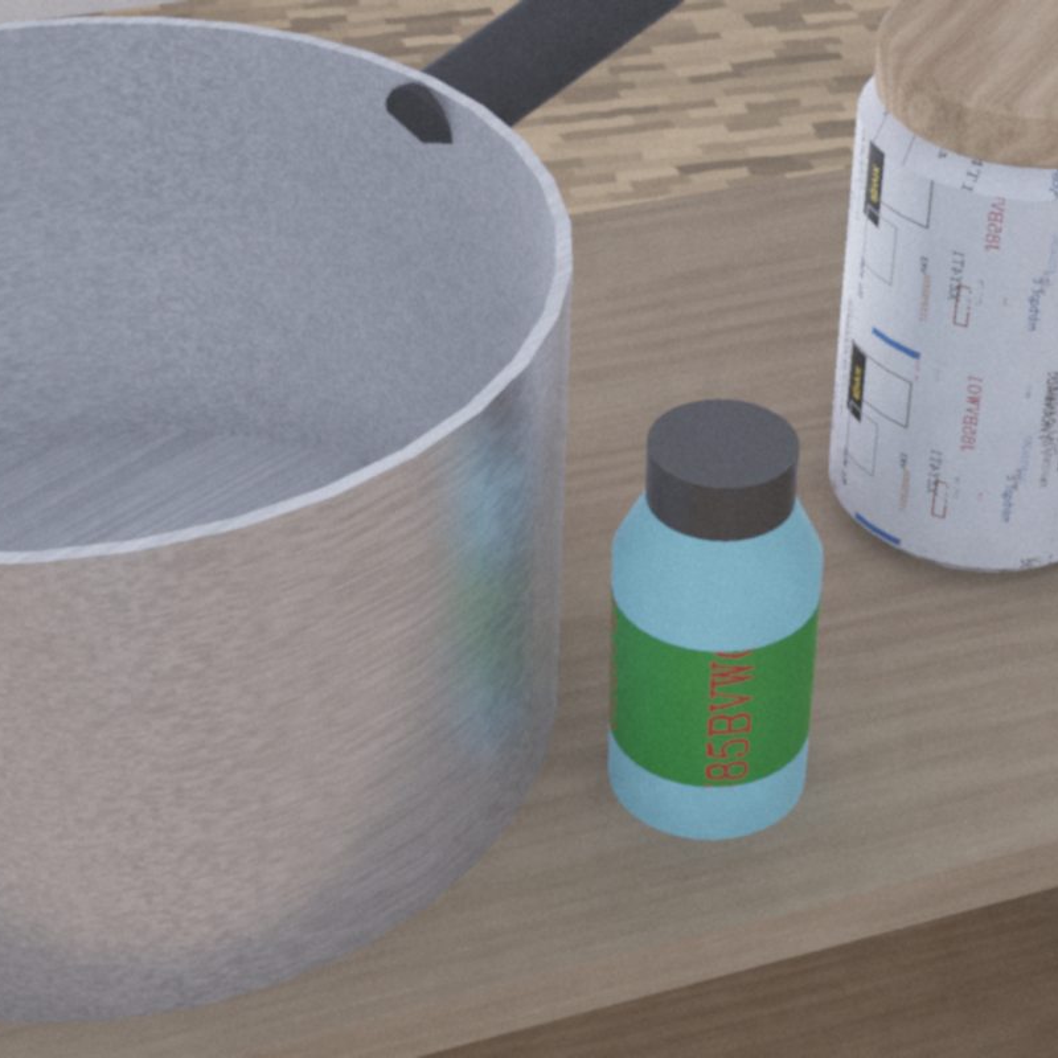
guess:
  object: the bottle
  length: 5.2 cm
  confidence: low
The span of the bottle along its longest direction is 9.4 cm.
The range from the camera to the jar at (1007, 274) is 54.8 cm.
